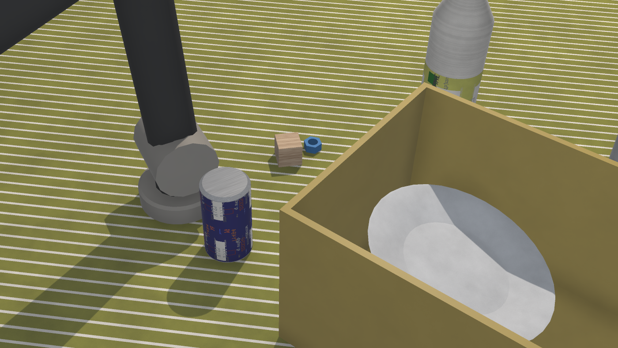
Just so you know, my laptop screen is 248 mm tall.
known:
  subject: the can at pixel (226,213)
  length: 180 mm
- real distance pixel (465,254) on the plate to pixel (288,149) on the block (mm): 478
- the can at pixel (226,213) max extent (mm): 180
